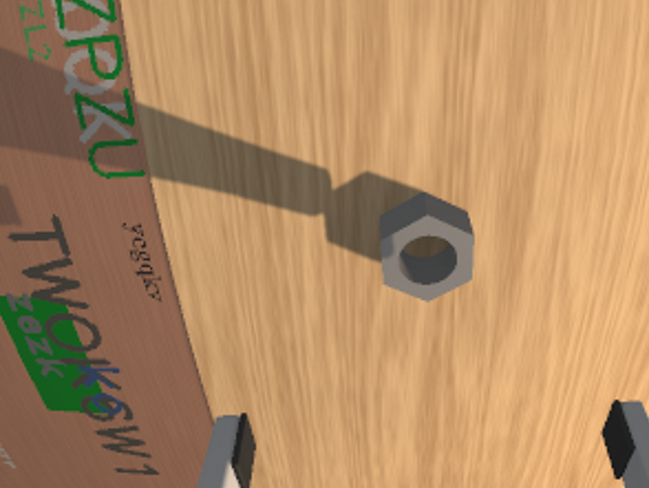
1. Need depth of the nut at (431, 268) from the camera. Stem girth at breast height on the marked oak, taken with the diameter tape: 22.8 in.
7 in
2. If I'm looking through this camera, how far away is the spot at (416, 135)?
6.3 in
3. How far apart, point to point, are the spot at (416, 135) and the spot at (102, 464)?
8.2 in
